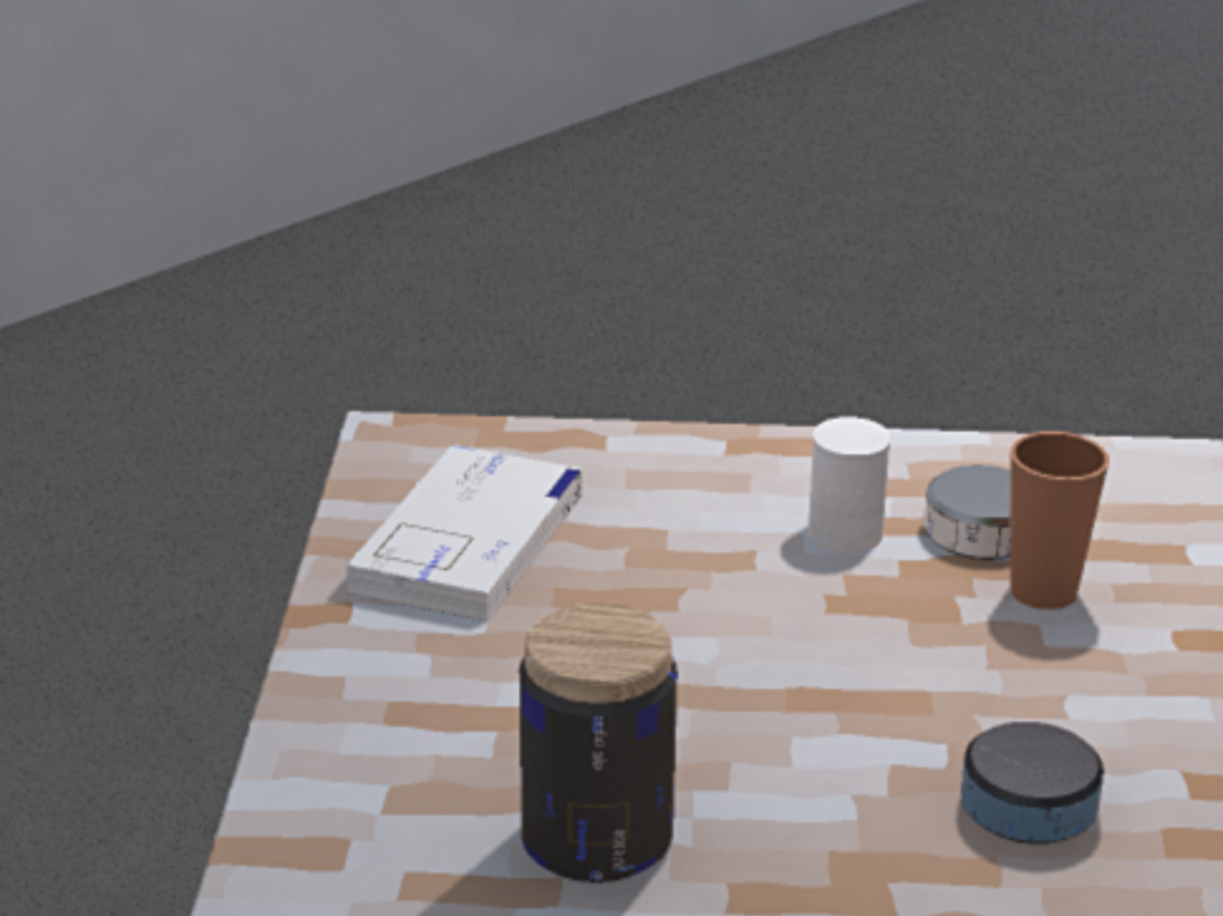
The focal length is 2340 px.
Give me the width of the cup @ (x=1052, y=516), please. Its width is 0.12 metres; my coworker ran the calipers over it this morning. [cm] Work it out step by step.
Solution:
Real span: about 12.0 cm (given)
There's nothing to calculate: the width is 12.0 cm.
